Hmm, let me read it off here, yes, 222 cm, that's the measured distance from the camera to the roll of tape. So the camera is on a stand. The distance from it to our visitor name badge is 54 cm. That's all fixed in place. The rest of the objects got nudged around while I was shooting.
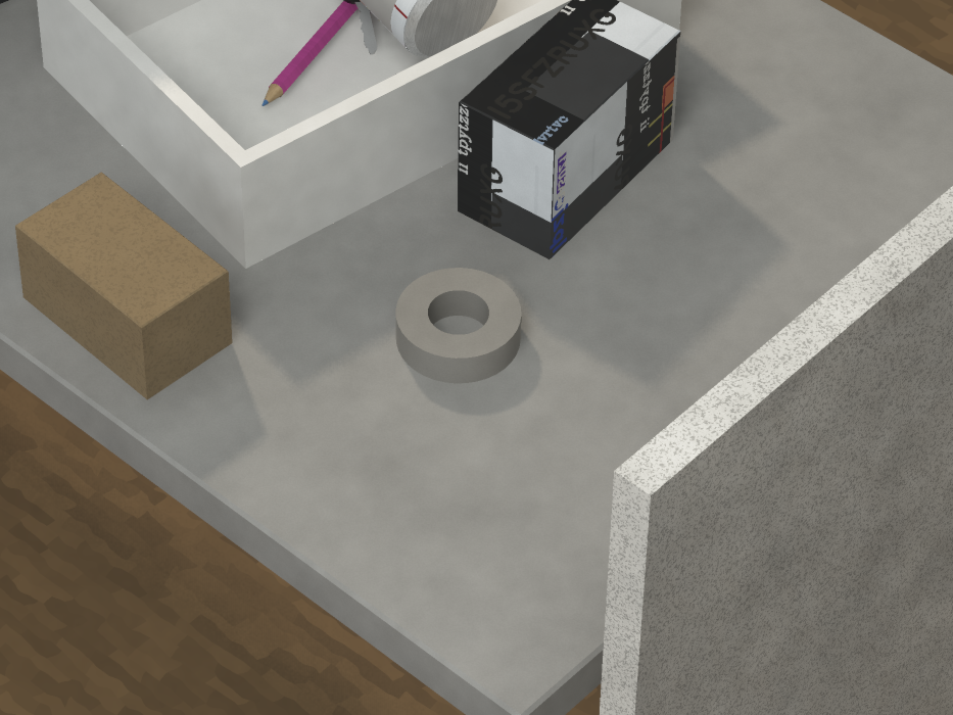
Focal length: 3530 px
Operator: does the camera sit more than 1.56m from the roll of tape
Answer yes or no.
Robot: Yes
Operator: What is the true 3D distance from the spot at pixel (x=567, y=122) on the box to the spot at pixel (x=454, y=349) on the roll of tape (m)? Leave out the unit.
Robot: 0.17
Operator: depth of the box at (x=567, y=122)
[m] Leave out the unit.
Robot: 2.25
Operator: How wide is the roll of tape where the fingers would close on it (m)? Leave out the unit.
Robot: 0.08
